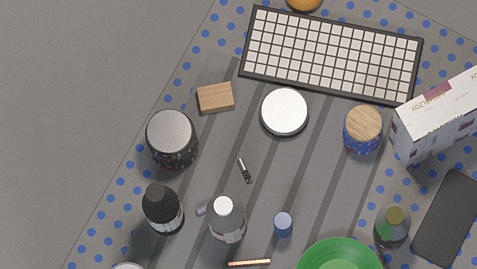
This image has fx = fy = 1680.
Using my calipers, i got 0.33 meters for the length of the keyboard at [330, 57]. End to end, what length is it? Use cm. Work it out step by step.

True size = 33.0 cm (your figure)
So the length is 33.0 cm.
